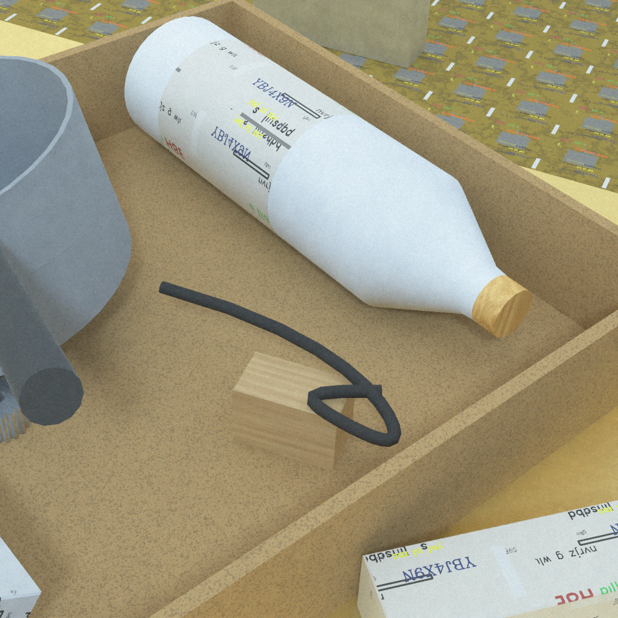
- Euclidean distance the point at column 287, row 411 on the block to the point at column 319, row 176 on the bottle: 5.9 in
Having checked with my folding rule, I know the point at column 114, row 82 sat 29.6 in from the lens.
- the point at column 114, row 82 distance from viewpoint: 29.6 in
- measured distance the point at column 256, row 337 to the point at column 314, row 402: 4.3 in
